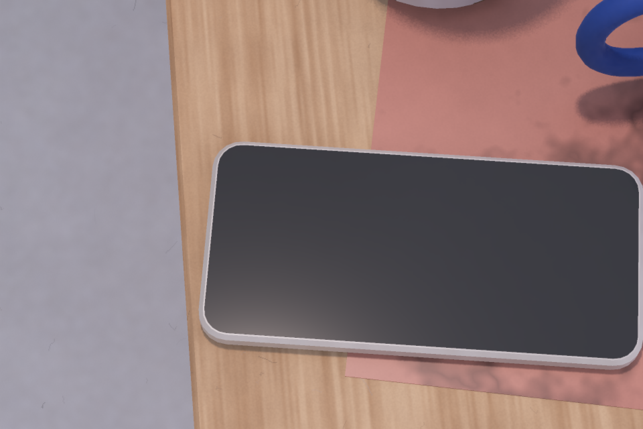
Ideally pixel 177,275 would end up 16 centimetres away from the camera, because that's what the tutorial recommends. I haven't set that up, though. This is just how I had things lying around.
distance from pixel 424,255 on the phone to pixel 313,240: 3.8 centimetres
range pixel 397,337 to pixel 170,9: 15.1 centimetres
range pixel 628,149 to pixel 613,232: 3.6 centimetres
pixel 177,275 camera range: 135.3 centimetres
